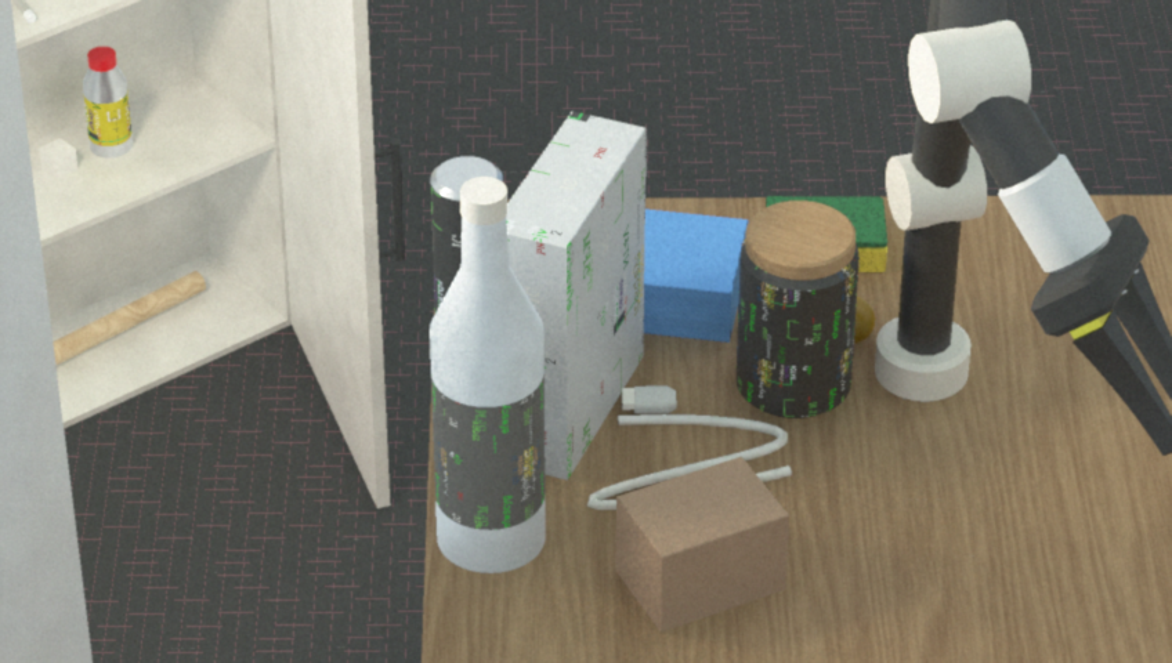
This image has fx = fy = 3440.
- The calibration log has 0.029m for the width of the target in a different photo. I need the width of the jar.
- 0.08m
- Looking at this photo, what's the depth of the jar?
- 2.44m
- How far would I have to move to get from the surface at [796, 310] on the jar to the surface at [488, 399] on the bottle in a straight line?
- 0.27m
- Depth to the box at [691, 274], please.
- 2.57m
